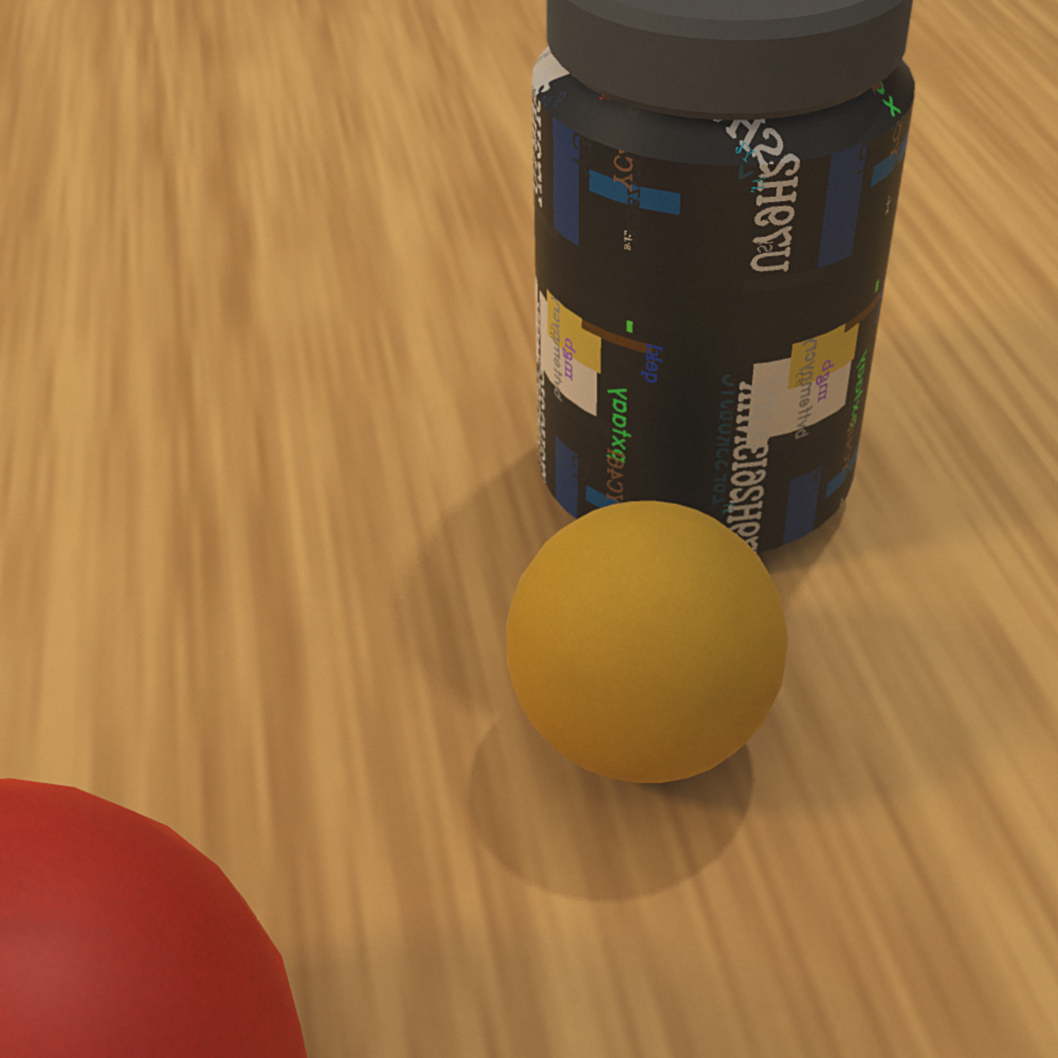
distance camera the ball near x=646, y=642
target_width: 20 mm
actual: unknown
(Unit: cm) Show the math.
True size ≈ 4.2 cm
Opposite edges: (506, 642), (787, 642)
Size in pixels = 787 − 506 = 281 px
Focal length ≈ 1500 px
Distance = focal length × true size ÷ size in pixels = 1500 × 4.2 ÷ 281 = 22.4 cm
